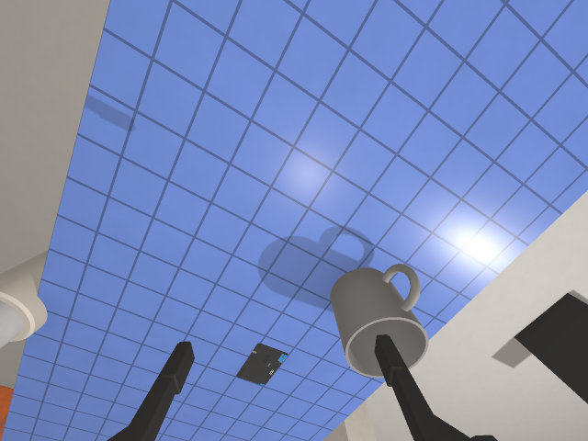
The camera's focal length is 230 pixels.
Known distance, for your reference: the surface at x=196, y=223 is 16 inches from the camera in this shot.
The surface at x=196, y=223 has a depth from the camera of 16 inches.
